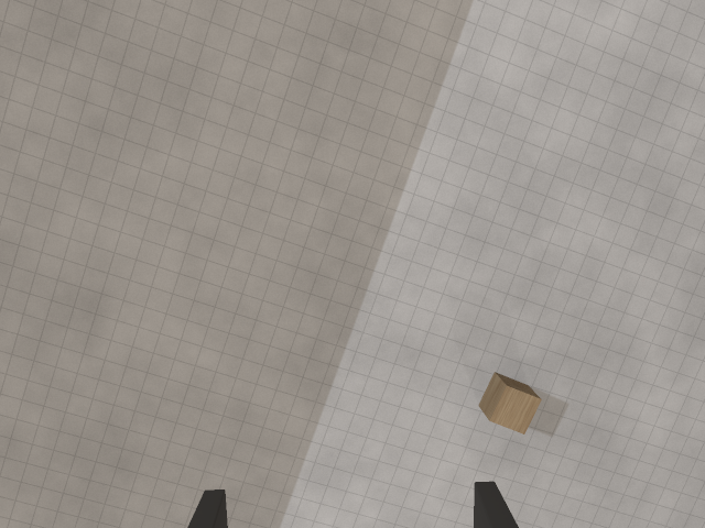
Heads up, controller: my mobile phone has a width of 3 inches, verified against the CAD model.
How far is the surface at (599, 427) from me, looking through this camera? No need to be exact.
~19 inches
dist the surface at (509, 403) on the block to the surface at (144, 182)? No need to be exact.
~11 inches
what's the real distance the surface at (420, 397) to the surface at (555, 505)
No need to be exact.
~5 inches
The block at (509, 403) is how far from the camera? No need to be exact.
~17 inches
